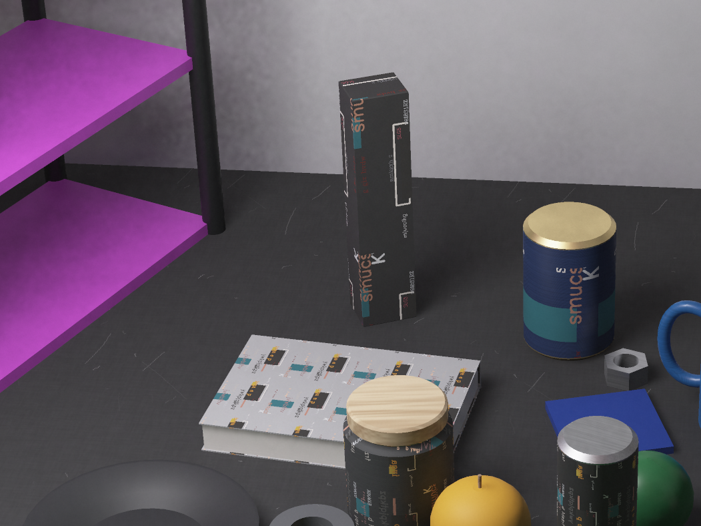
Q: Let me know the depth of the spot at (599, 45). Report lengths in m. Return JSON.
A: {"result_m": 1.93}
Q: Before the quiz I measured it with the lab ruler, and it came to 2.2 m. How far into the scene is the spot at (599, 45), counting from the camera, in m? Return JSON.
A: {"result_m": 2.2}
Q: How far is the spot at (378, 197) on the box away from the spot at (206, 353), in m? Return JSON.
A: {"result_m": 0.22}
